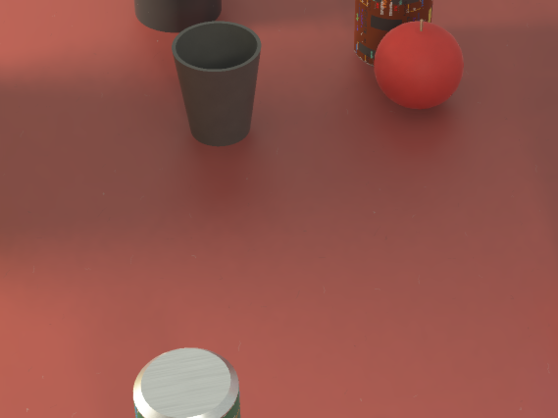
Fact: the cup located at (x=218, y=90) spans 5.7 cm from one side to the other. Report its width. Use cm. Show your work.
Real size ~ 5.7 cm (given)
So the width is 5.7 cm.
